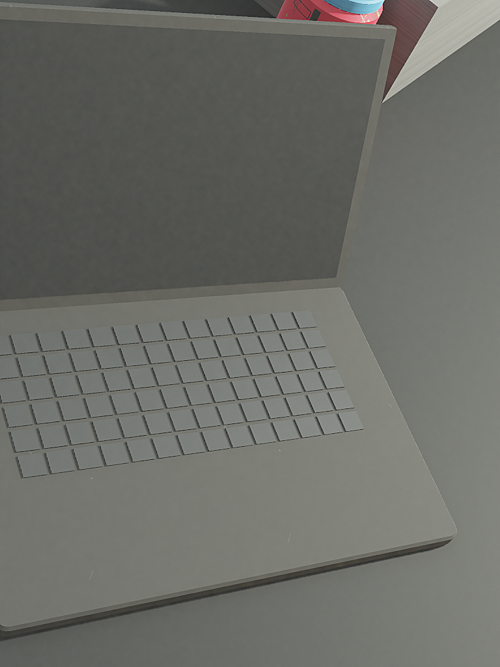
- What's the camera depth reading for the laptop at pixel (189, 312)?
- Roughly 87.6 centimetres.
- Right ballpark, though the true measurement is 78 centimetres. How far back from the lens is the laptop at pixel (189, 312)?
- That's given as 78 centimetres.
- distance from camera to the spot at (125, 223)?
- That's 73.8 centimetres.
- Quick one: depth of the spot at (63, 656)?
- It's 61.8 centimetres away.
